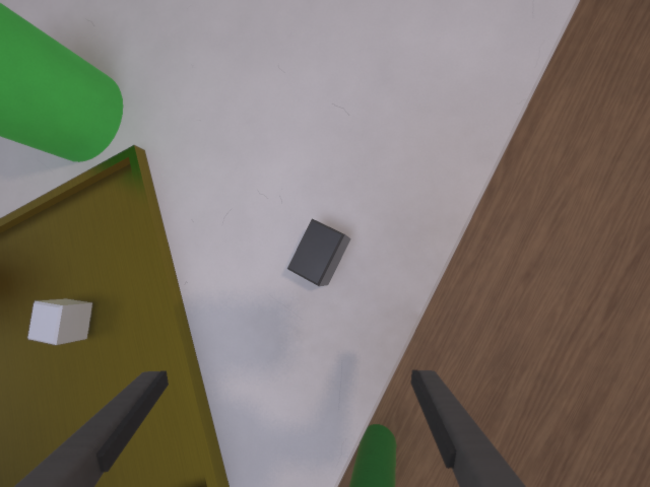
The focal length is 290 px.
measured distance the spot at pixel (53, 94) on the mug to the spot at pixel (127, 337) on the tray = 0.176 m.
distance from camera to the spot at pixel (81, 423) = 0.221 m.
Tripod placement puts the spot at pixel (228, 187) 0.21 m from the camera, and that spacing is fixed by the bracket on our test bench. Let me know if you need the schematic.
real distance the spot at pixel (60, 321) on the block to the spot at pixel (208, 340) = 0.105 m.
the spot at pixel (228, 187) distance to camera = 0.21 m.
